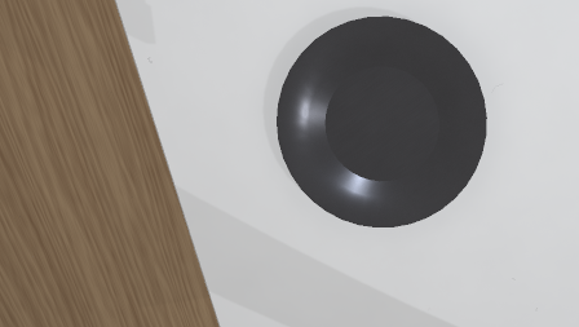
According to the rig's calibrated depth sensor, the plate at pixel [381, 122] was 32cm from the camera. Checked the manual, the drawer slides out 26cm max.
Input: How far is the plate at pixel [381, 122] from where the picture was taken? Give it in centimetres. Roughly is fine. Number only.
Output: 32
